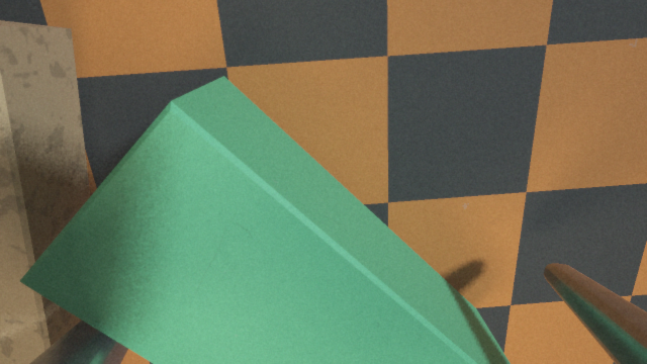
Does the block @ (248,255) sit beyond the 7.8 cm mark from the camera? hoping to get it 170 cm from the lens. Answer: no
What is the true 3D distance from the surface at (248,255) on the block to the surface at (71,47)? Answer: It's about 6.2 cm.
